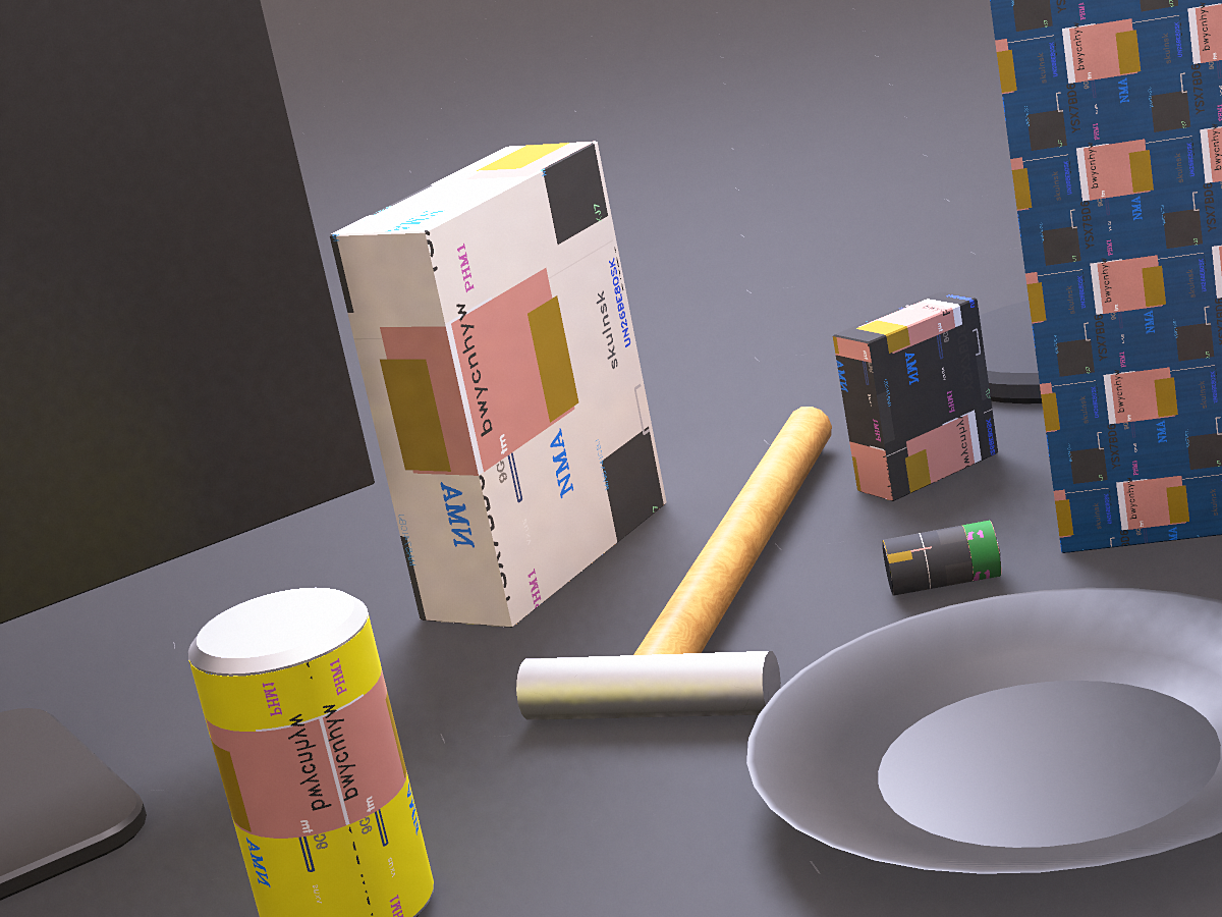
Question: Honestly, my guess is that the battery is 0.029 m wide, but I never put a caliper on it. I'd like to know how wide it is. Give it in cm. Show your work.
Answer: Depth ≈ 101.6 cm
Edge pixels: (937, 530), (947, 584)
Size in pixels = √((947 − 937)² + (584 − 530)²) = 55 px
Focal length ≈ 2250 px
True size = depth × size in pixels ÷ focal length = 101.6 × 55 ÷ 2250 = 2.5 cm
